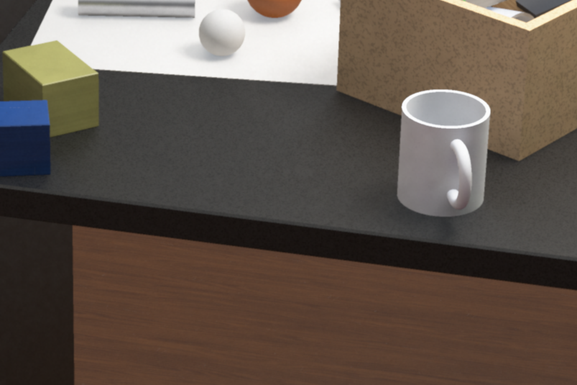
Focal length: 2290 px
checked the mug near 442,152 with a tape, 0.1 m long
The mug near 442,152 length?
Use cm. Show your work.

Real size = 10.0 cm (given)
Answer: 10.0 cm
